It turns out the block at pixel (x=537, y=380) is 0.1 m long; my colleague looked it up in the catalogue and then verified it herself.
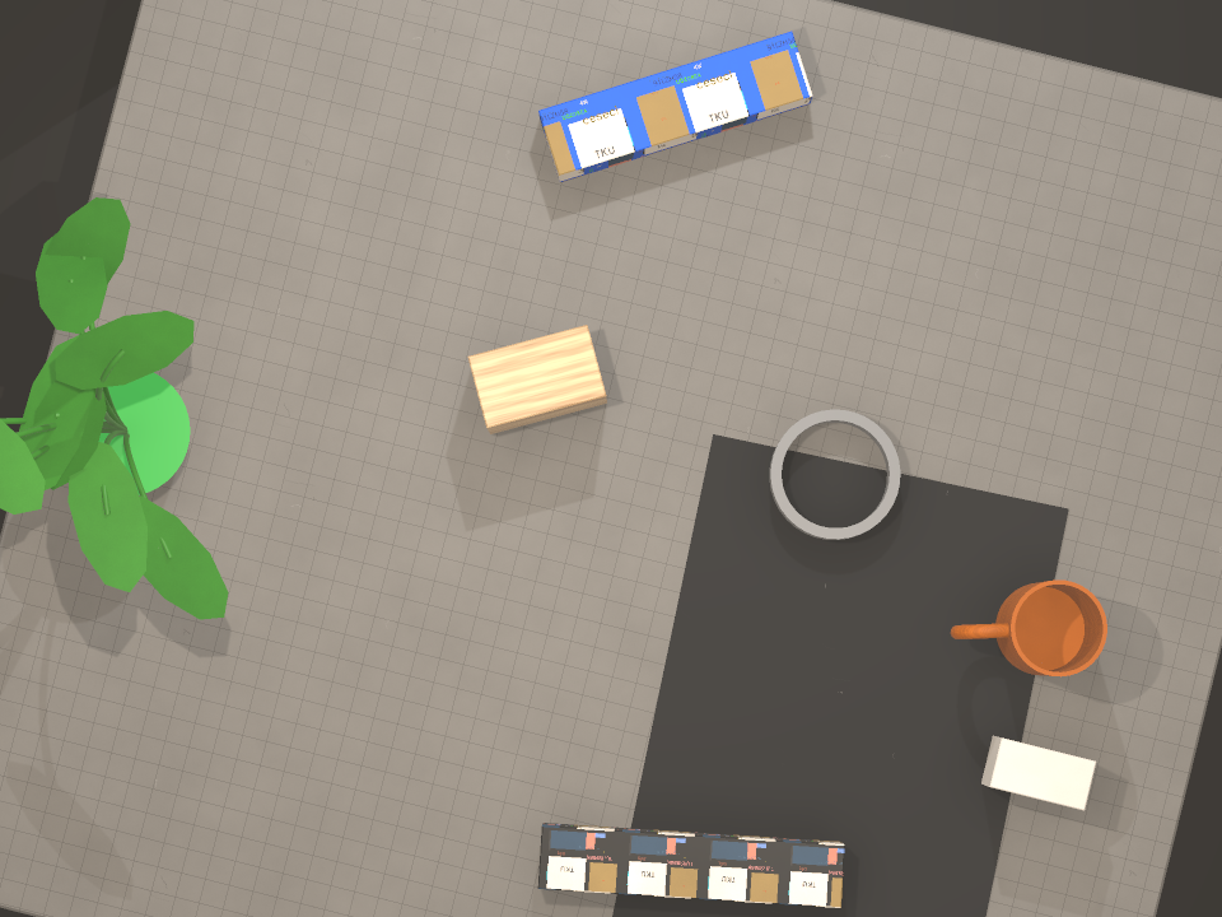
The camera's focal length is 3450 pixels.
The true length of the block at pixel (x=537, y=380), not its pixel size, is 0.1 m.
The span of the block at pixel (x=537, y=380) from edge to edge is 0.07 m.
